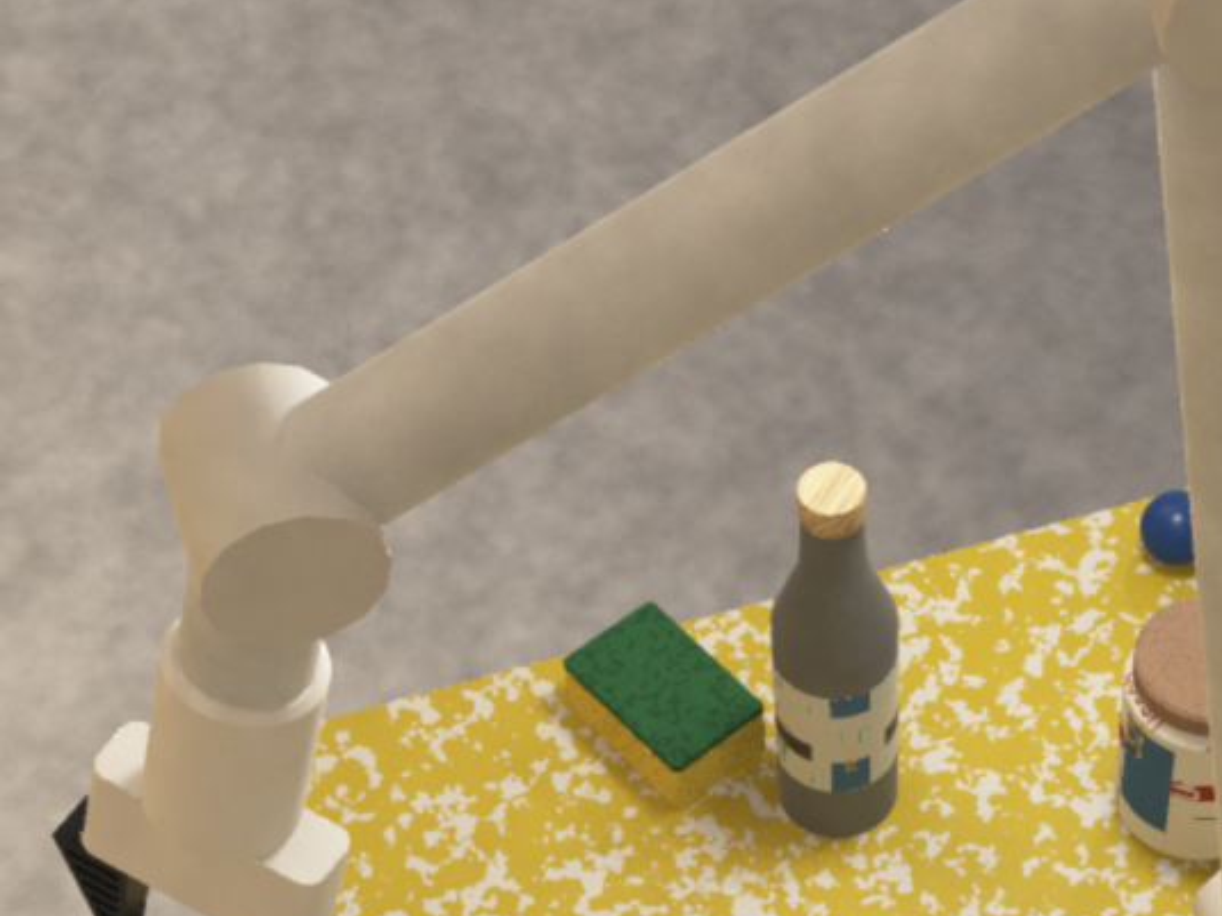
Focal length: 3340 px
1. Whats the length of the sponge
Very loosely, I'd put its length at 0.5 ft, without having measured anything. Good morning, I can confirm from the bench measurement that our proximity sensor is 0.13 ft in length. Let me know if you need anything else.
About 0.3 ft.
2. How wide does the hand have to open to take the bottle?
About 0.2 ft.
